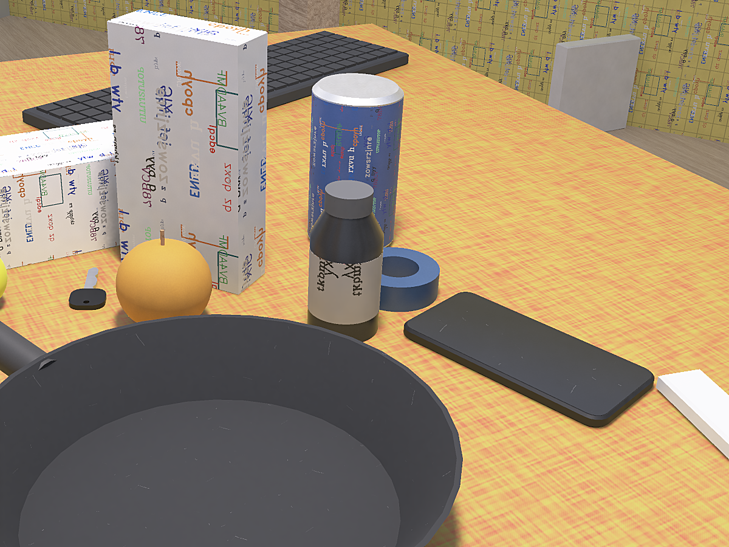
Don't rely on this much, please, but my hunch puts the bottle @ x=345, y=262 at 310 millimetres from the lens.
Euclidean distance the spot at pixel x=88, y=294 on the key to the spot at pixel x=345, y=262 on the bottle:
185 millimetres.
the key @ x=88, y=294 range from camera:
711 millimetres.
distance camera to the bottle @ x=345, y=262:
651 millimetres.
